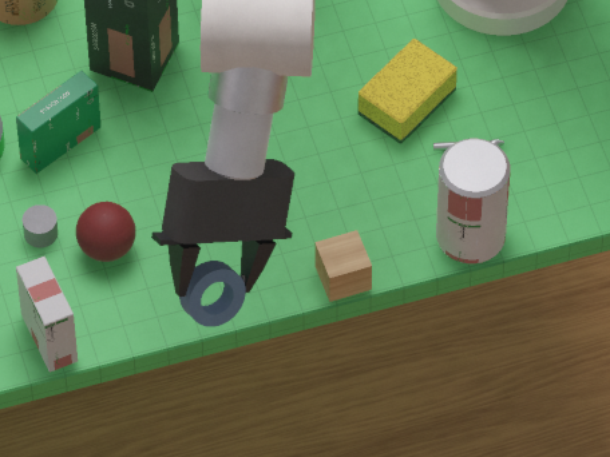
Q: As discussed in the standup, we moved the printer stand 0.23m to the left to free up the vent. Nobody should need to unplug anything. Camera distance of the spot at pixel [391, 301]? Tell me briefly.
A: Maybe 3.88m.
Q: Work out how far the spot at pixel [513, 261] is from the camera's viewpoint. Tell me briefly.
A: Depth: 3.89m.
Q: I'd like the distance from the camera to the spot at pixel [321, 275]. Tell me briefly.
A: Its depth is about 3.86m.
